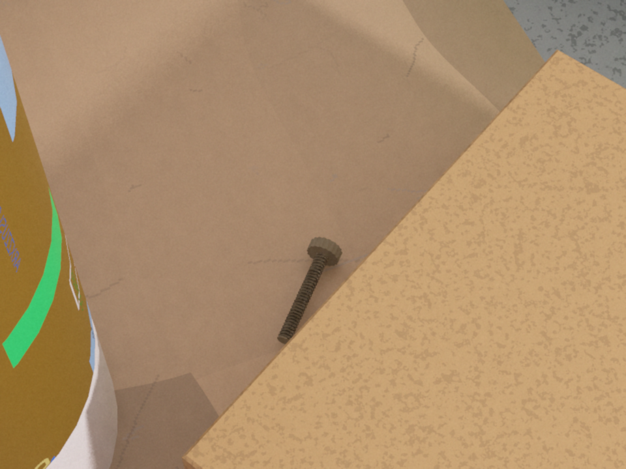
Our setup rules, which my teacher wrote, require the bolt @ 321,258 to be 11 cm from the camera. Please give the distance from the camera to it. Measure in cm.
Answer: Approximately 36.5 cm.
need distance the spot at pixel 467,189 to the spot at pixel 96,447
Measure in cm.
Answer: Approximately 11.3 cm.
